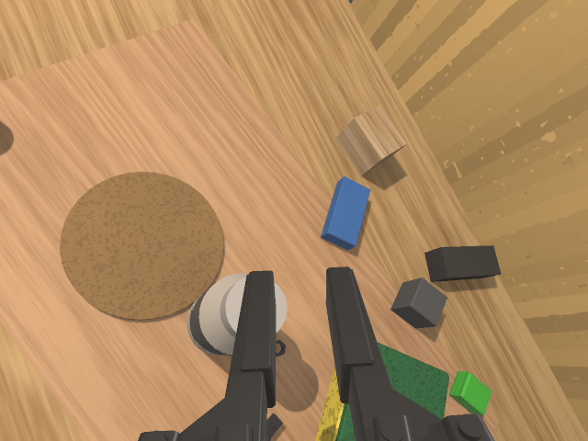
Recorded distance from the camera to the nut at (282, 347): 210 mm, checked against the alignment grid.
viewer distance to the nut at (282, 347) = 210 mm
